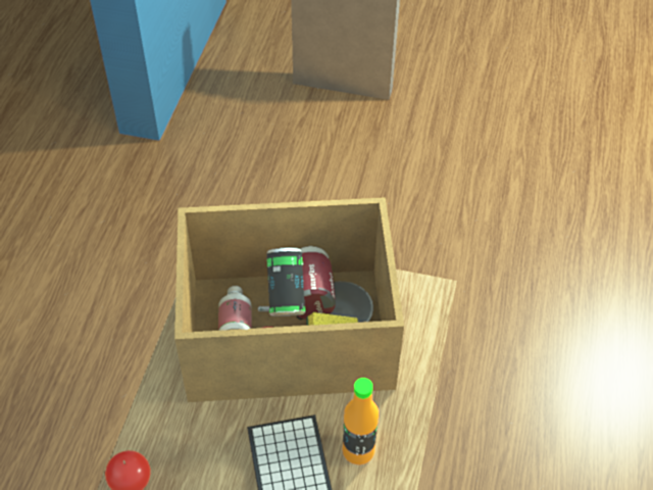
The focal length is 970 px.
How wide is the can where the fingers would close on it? I'd estimate 0.06 m.
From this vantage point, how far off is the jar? The depth is 1.86 m.
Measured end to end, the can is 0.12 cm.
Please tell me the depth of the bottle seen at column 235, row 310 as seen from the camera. It's about 1.88 m away.
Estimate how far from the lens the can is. Its depth is about 1.79 m.
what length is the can It looks closer to 0.12 m, so I'd double-check that 0.12 cm.
